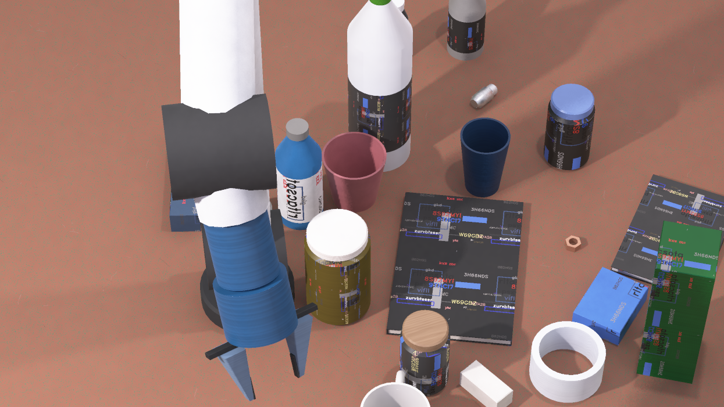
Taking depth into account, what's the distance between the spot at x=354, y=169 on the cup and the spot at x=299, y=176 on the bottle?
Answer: approximately 0.15 m
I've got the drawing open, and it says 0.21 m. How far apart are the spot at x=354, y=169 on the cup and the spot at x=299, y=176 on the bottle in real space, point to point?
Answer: 0.21 m
